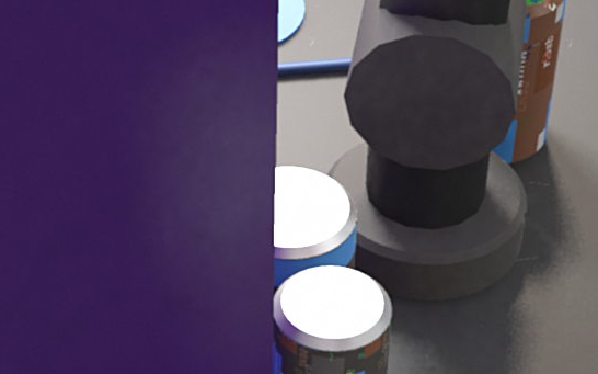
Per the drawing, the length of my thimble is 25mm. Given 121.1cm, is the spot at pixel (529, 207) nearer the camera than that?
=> Yes.
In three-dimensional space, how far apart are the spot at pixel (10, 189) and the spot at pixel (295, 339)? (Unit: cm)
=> Roughly 20.8cm in a straight line.
